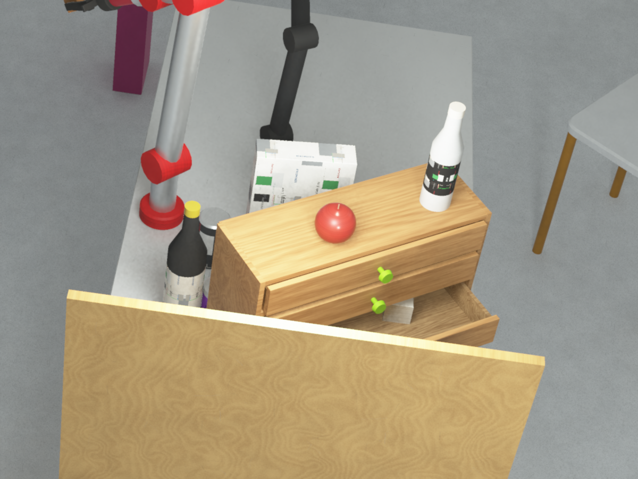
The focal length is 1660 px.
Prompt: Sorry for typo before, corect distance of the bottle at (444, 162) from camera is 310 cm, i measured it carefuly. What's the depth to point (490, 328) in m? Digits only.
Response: 3.25

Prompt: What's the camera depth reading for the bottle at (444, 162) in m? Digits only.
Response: 3.1

